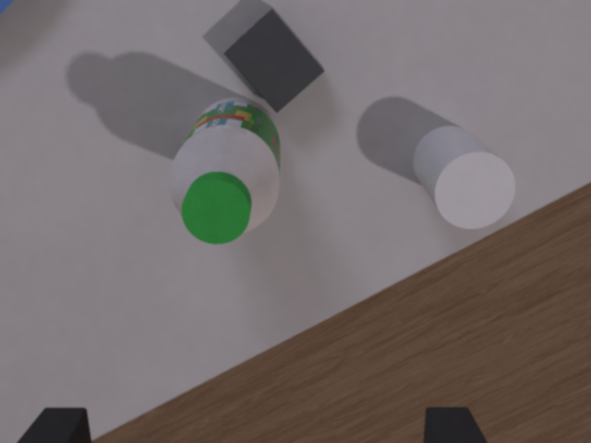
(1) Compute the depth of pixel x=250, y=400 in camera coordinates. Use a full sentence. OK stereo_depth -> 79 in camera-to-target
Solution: The z-distance from the camera to pixel x=250, y=400 is 79 in.
